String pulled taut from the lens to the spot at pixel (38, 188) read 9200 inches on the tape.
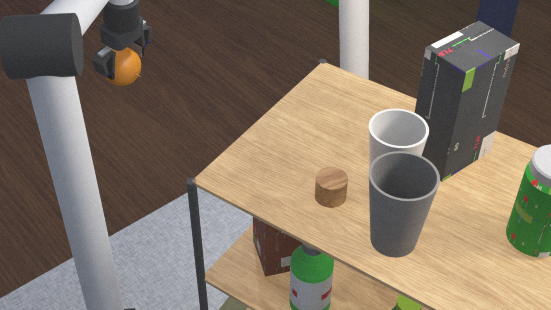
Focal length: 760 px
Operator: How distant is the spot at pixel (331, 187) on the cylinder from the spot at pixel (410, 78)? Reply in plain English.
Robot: About 77.4 inches.
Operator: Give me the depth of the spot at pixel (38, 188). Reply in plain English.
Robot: That 9200 inches doesn't fit this picture. I'd estimate 92.6 inches.
